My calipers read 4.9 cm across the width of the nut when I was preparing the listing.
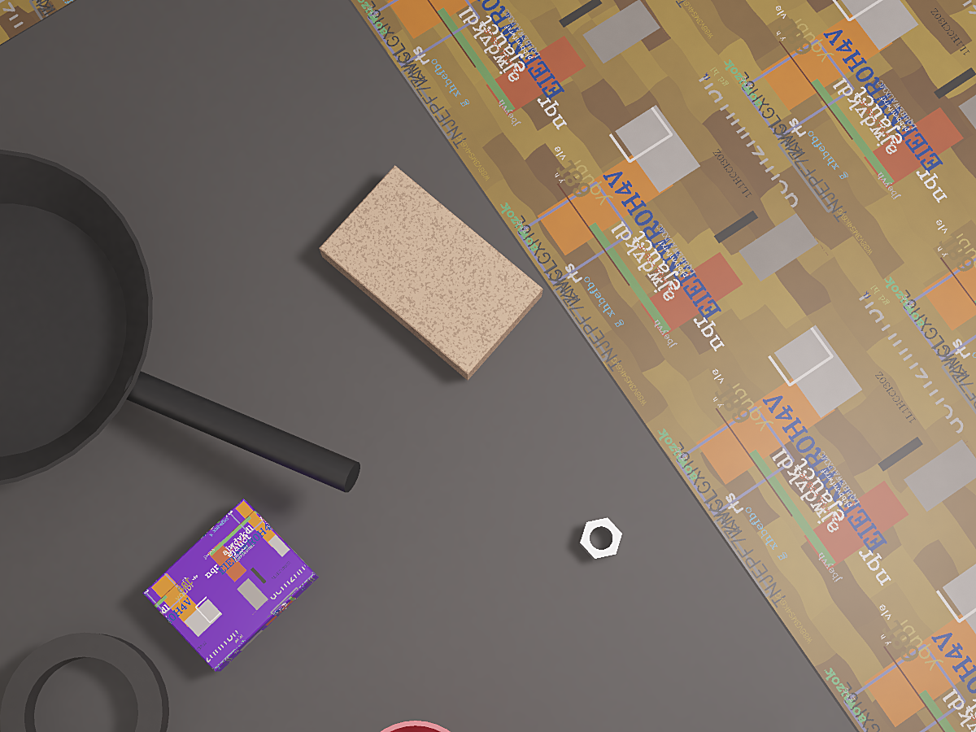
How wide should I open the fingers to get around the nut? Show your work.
True size ~ 4.9 cm (given)
So the width is 4.9 cm.
